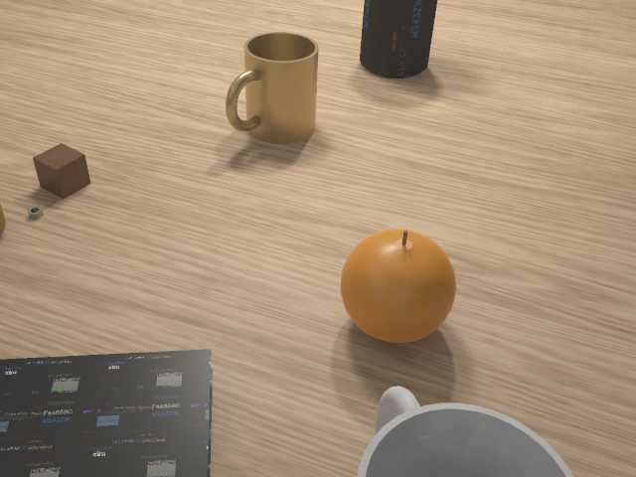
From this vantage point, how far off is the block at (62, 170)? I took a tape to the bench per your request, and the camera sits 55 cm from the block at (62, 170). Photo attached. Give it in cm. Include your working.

Distance = 55.0 cm (your figure)
There's nothing to calculate: the depth is 55.0 cm.
